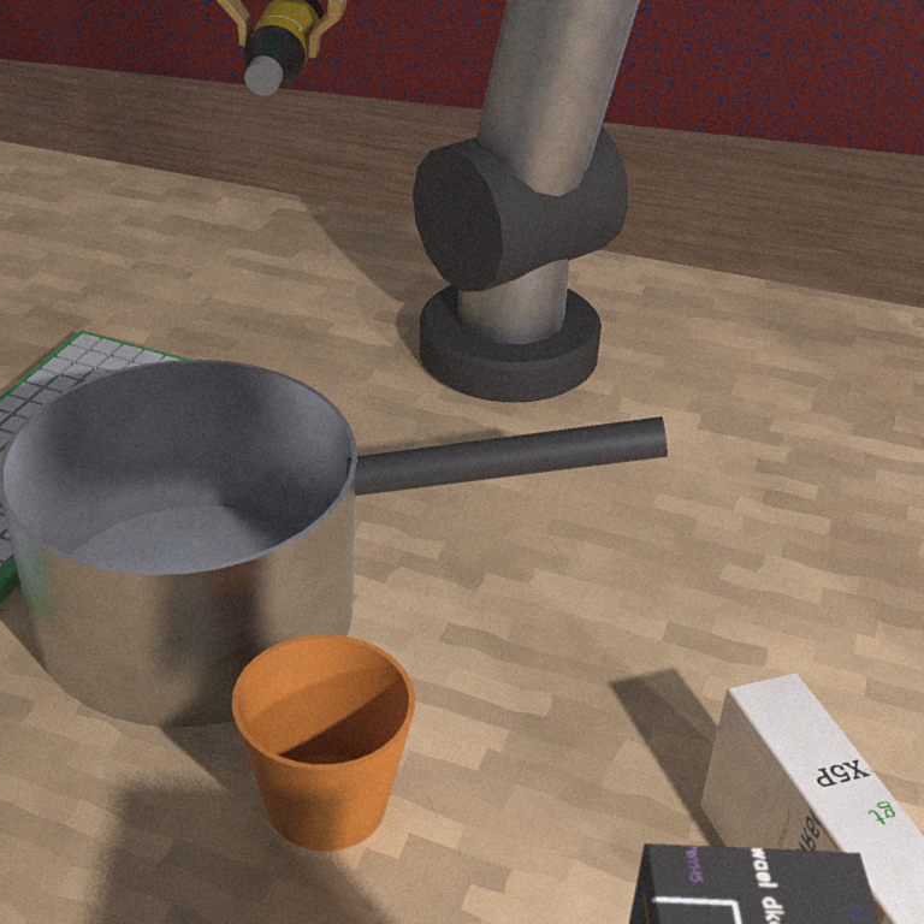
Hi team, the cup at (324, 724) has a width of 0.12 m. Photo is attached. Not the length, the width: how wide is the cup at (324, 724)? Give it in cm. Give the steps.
Actual size ≈ 12.0 cm (as stated)
There's nothing to calculate: the width is 12.0 cm.
